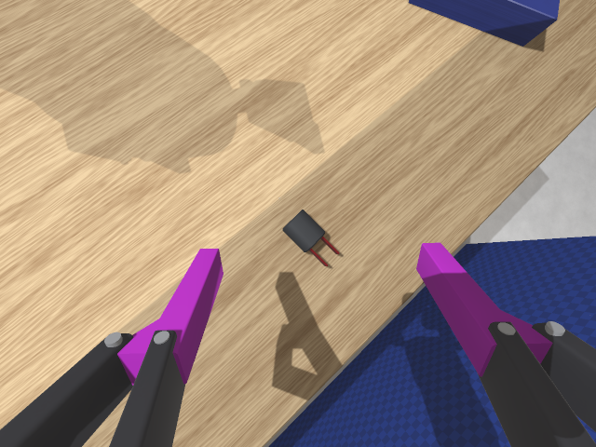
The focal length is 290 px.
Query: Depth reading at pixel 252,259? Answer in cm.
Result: 21.9
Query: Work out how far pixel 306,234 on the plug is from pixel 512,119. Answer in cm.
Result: 22.5
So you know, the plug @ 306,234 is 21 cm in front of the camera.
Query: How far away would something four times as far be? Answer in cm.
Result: 84
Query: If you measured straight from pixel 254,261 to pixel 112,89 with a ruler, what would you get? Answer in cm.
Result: 16.6
